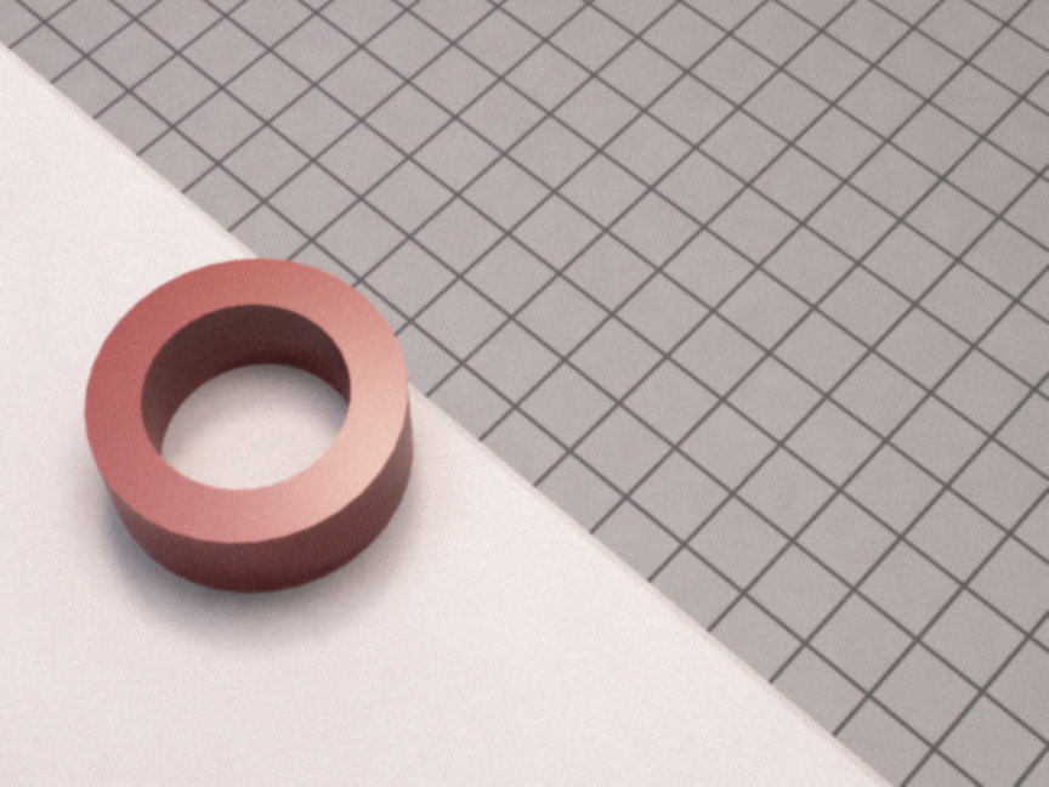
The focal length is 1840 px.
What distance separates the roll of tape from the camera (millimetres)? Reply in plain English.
Roughly 294 millimeters.
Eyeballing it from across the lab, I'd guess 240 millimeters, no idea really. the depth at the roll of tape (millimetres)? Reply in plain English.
Its depth is about 294 millimeters.
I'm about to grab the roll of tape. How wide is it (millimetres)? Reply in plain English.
I'd say 48 millimeters.
